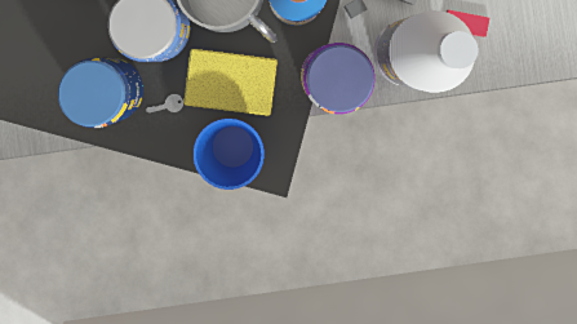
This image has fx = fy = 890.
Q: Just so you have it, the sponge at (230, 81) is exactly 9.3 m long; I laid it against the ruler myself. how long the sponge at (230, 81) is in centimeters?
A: About 9.3 cm, going by the photo. Is 9.3 m a typo?
